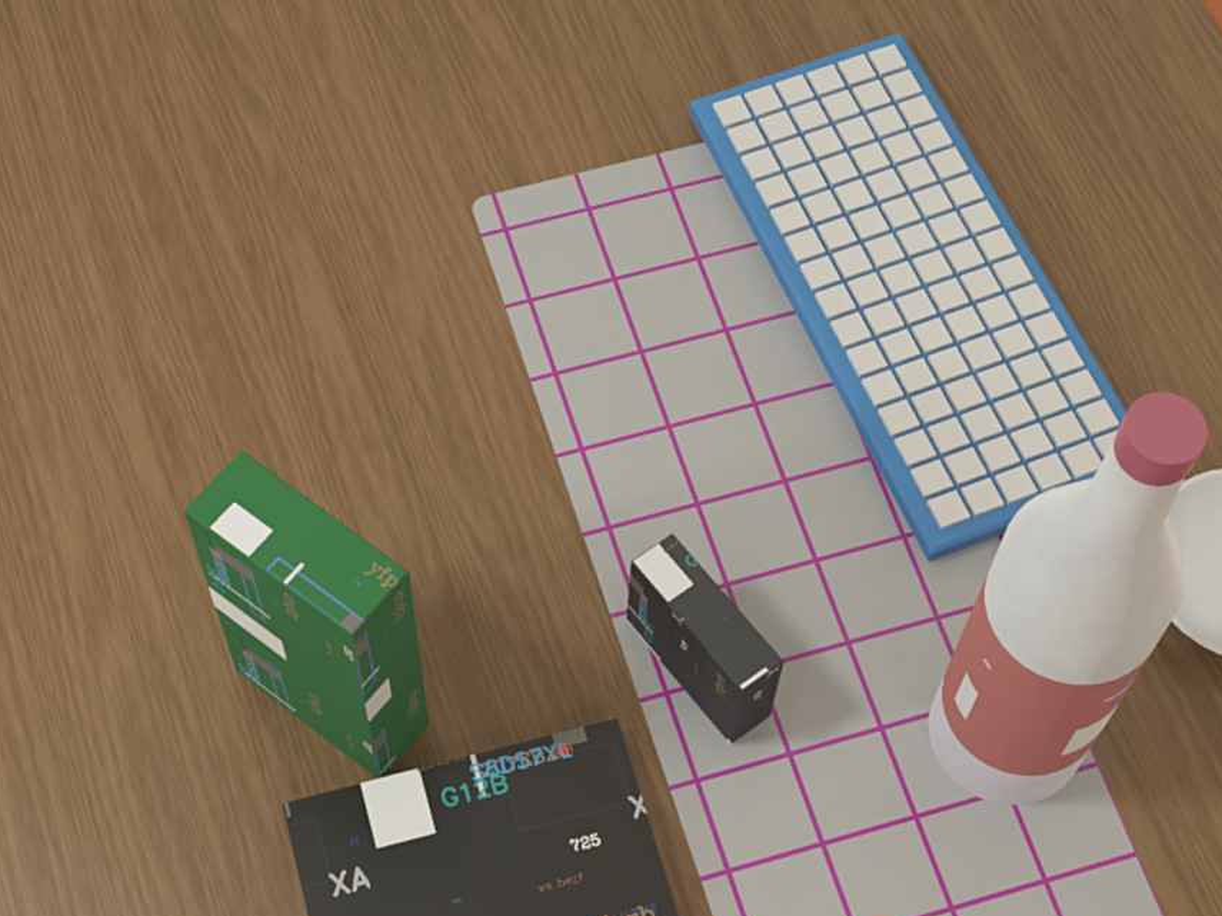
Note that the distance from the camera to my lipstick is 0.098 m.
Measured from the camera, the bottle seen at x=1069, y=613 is 0.865 m away.
